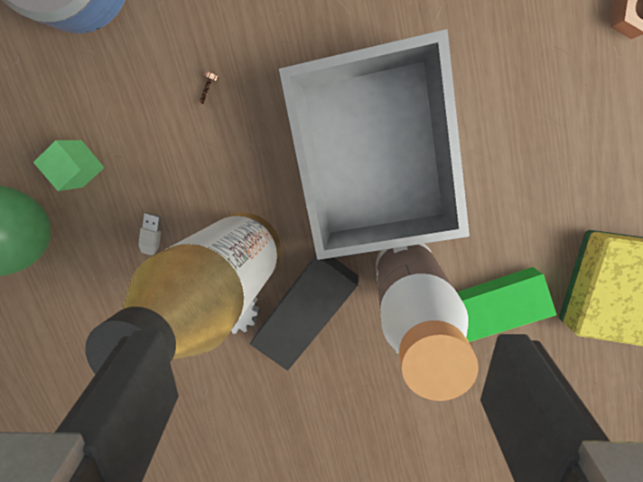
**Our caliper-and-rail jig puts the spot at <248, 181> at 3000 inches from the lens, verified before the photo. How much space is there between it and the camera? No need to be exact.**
I think there's been a mix-up: it looks like 11 inches, not 3000 inches.

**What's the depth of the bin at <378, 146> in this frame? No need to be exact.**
approx. 10 inches

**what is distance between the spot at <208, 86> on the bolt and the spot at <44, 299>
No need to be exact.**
approx. 9 inches

